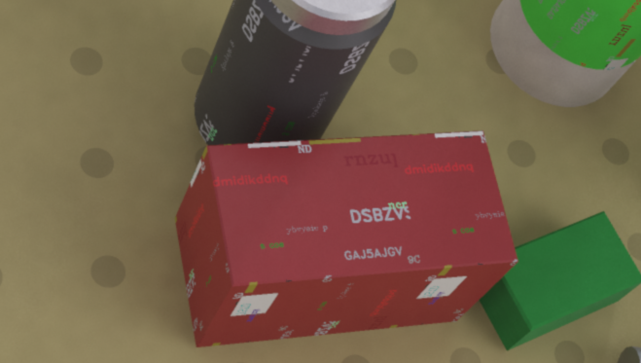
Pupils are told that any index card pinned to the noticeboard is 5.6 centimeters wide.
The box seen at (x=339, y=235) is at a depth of 58.9 centimeters.
